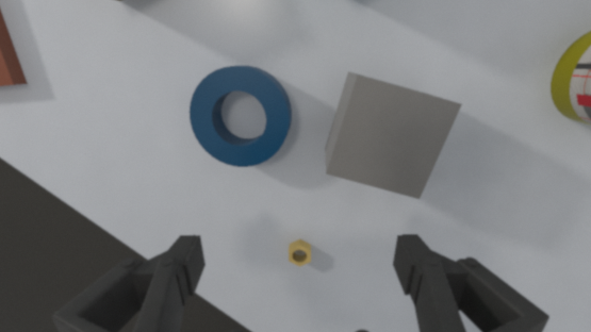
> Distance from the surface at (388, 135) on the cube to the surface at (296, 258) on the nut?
about 0.121 metres
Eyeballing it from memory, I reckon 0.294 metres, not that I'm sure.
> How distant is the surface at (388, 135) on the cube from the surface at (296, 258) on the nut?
about 0.121 metres
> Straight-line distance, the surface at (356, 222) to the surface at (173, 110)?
about 0.145 metres
